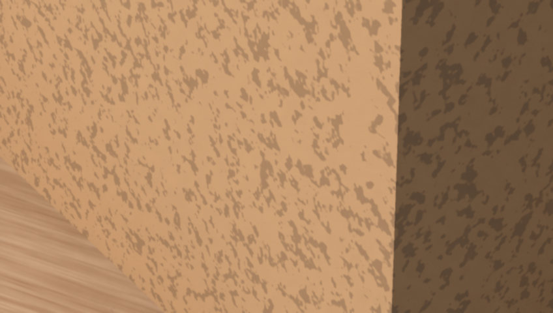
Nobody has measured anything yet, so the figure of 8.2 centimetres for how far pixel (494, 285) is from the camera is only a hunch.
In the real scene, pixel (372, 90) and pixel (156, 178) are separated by 12.5 centimetres, point to point.
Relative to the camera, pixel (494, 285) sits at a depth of 39 centimetres.
